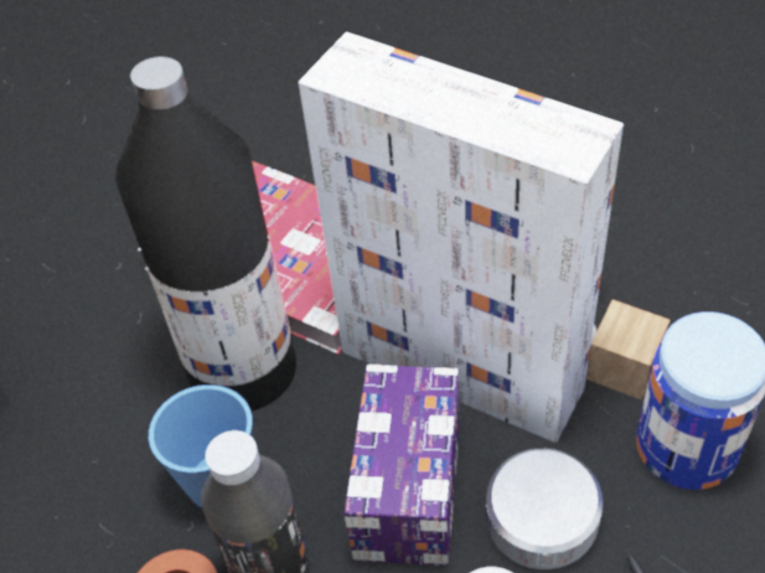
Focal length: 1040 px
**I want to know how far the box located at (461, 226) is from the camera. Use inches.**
Roughly 27 inches from the viewpoint.

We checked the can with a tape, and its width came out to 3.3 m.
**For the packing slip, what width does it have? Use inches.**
That 3.3 m doesn't fit this picture. I'd estimate 3.3 inches.

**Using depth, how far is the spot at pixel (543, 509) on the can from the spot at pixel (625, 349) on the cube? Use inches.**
~5.9 inches

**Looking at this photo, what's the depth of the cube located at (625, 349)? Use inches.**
32.6 inches from the camera.

